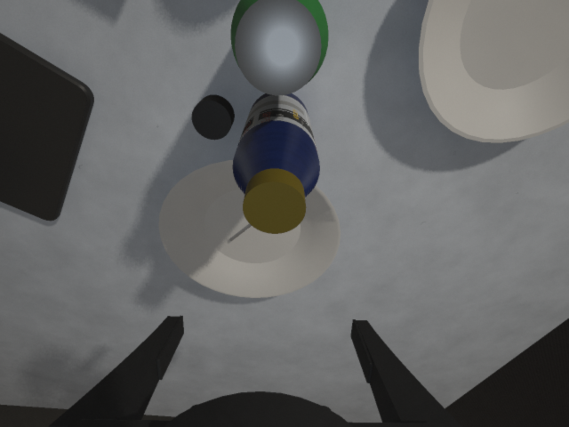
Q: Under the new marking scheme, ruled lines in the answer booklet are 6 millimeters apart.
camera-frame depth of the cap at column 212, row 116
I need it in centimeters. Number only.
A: 21.3
